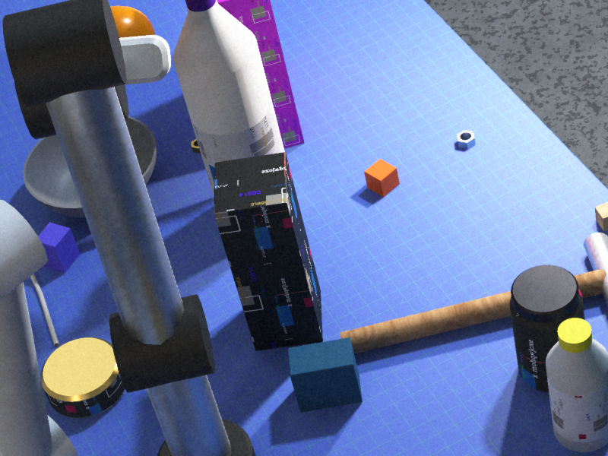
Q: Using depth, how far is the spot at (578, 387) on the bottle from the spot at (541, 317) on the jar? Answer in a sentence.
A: A string stretched from the spot at (578, 387) on the bottle to the spot at (541, 317) on the jar would measure 0.08 m.
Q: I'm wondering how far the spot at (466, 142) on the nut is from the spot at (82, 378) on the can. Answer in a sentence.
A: Between the spot at (82, 378) on the can and the spot at (466, 142) on the nut, the distance is 0.51 m.
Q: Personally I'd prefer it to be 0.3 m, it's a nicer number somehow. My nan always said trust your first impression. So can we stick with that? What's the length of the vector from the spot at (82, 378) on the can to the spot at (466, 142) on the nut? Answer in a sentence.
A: The segment joining the spot at (82, 378) on the can and the spot at (466, 142) on the nut has a length of 0.51 m.
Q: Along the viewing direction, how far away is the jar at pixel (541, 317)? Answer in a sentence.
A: The scene depth at the jar at pixel (541, 317) is 1.57 m.
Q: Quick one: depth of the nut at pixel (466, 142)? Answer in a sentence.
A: Along the camera's viewing axis, the nut at pixel (466, 142) is 1.9 m out.
